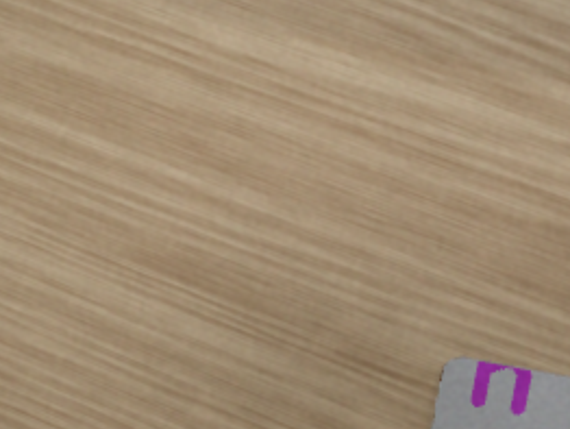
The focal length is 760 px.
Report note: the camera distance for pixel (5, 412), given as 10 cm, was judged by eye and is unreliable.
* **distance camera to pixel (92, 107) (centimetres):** 12
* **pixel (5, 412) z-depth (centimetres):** 13
